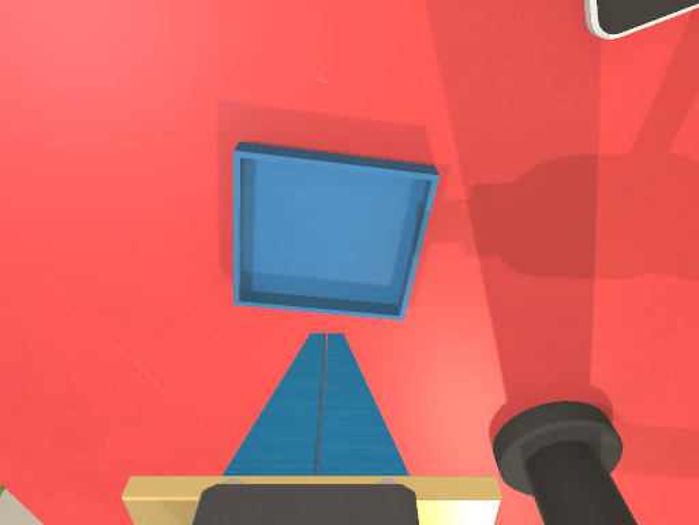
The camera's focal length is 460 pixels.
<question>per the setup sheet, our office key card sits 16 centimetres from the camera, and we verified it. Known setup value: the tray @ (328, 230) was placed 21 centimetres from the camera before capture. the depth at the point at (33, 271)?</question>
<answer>22.1 centimetres.</answer>
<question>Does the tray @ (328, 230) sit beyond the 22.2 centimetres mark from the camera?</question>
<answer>No.</answer>
